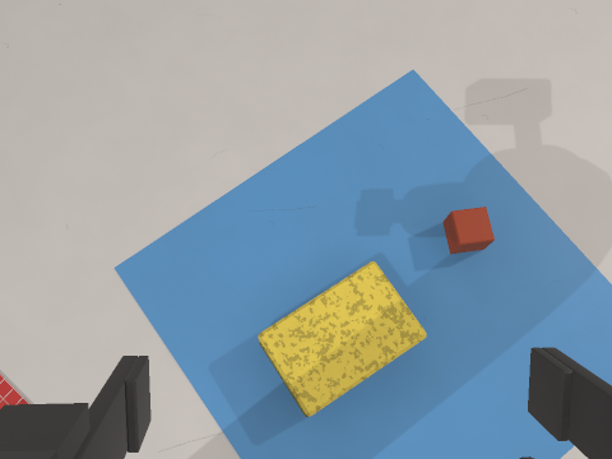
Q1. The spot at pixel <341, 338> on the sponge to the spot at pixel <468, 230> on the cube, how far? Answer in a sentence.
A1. The straight-line distance between the spot at pixel <341, 338> on the sponge and the spot at pixel <468, 230> on the cube is 109 millimetres.

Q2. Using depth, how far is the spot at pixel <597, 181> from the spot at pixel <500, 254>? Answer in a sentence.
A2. In the real scene, the spot at pixel <597, 181> and the spot at pixel <500, 254> are separated by 91 millimetres, point to point.

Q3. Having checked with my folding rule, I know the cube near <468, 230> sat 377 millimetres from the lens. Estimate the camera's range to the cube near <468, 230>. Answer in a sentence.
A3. The cube near <468, 230> is at a depth of 377 millimetres.

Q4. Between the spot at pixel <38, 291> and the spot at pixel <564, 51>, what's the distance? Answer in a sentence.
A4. From the spot at pixel <38, 291> to the spot at pixel <564, 51> it is 406 millimetres.

